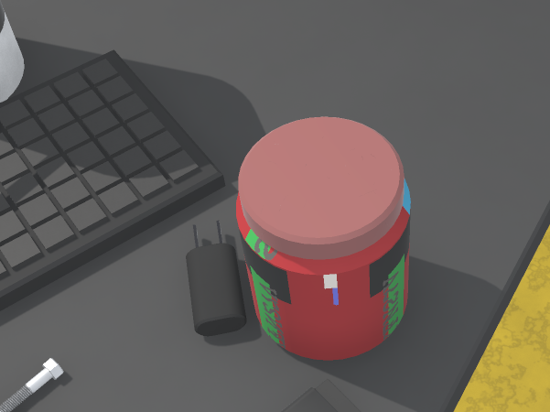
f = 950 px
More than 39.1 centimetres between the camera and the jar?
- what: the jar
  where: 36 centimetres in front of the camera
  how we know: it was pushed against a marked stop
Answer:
no
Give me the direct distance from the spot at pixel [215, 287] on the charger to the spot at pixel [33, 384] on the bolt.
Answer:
8.8 centimetres
